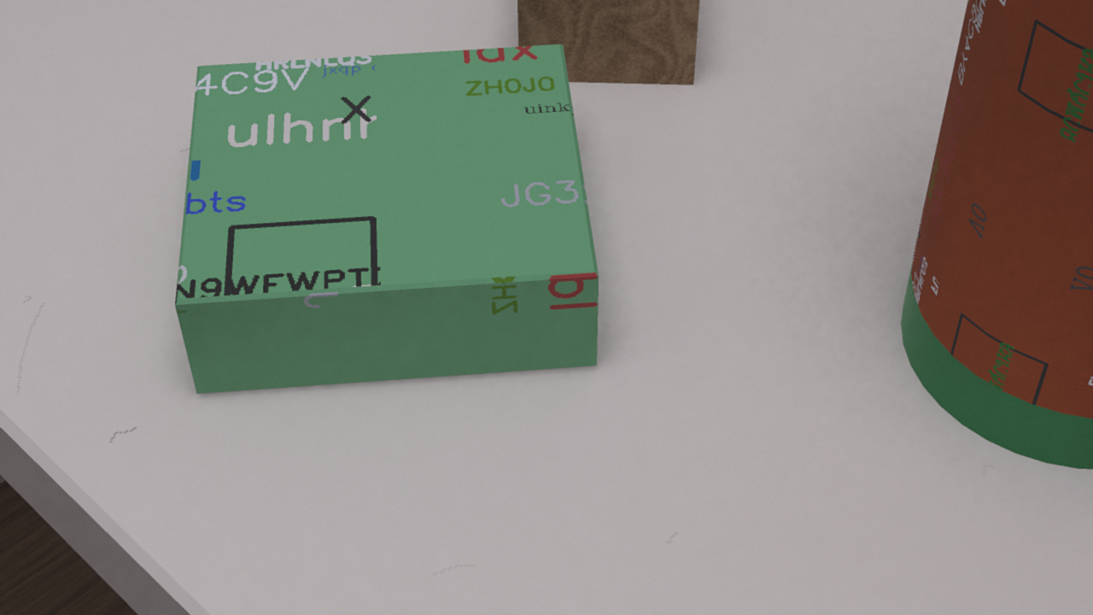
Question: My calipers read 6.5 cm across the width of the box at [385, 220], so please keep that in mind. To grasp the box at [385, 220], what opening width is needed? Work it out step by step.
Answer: True size = 6.5 cm, as given
Answer: 6.5 cm
